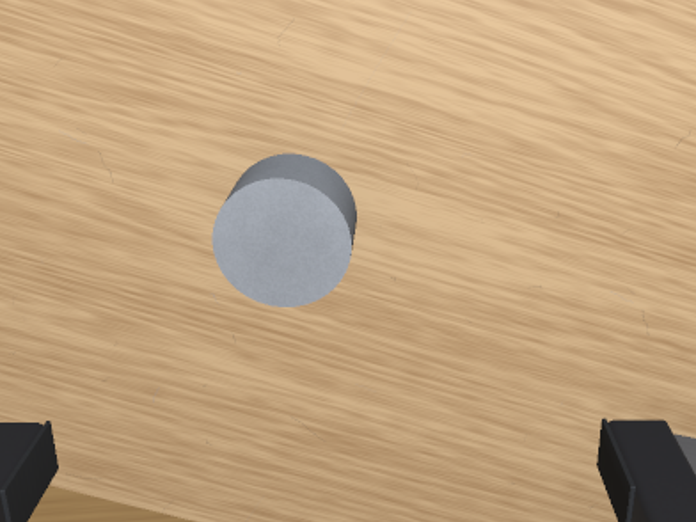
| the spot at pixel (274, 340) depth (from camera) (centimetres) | 25 |
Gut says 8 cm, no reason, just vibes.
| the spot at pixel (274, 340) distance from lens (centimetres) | 25 |
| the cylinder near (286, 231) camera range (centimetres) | 22 |
